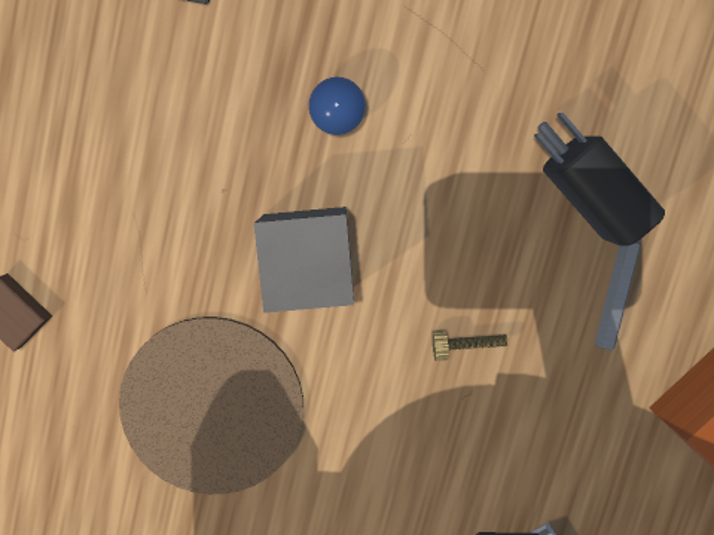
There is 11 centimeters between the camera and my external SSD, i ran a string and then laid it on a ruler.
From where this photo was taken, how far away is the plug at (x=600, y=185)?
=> Around 30.8 centimeters.
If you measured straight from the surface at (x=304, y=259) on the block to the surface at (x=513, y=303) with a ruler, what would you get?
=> Around 10.9 centimeters.
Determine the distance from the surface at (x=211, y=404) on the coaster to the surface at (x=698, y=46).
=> Around 28.1 centimeters.
